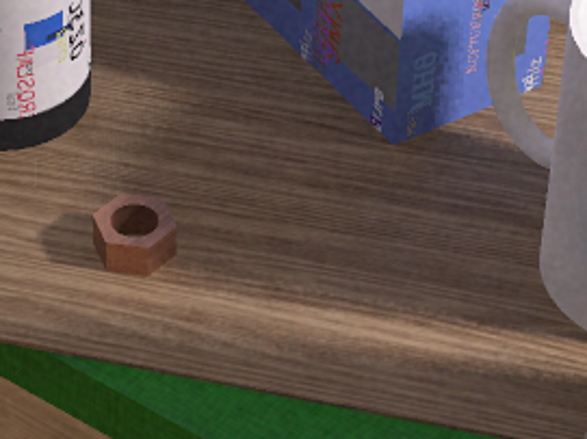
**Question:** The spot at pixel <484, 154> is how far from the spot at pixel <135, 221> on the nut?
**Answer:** Somewhere around 132 millimeters.

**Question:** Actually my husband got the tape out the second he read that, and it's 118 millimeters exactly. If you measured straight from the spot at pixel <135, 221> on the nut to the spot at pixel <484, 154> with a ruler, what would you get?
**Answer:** Straight line: 118 millimeters.

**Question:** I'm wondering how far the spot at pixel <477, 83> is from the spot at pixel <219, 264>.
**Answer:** I get 112 millimeters.

